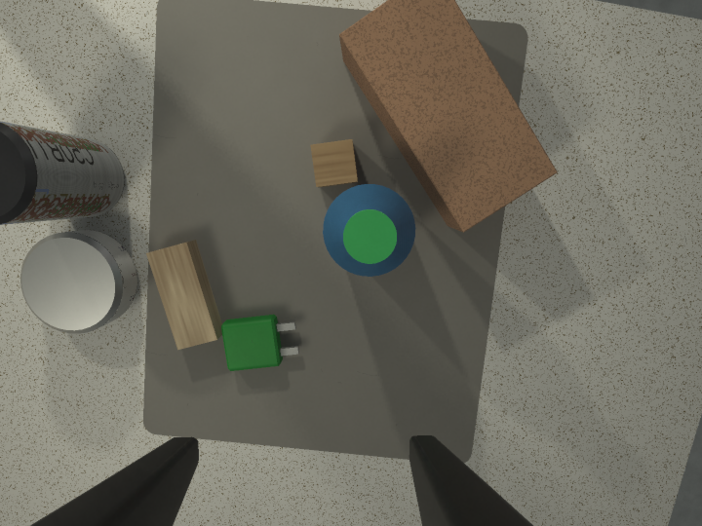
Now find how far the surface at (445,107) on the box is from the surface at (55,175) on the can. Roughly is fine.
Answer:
Approx. 10 inches
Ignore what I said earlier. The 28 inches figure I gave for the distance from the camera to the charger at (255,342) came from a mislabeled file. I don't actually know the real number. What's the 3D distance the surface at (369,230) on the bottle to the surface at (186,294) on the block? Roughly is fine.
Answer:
Approx. 8 inches
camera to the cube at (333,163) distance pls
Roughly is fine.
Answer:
Approx. 15 inches
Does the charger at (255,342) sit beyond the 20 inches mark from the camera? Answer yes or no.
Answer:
No
